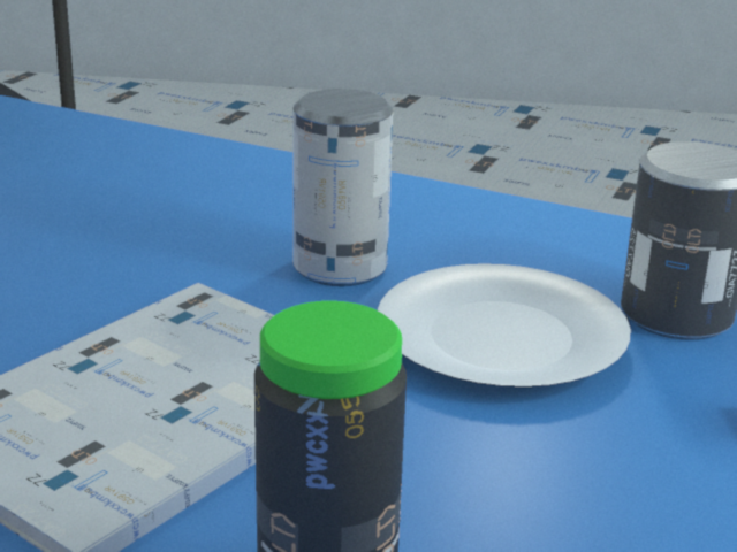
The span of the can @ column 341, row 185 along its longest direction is 13.3 centimeters.
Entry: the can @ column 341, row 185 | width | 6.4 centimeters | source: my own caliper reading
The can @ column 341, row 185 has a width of 6.4 centimeters.
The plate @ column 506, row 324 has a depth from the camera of 78.1 centimeters.
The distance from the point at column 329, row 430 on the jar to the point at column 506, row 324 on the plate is 32.7 centimeters.
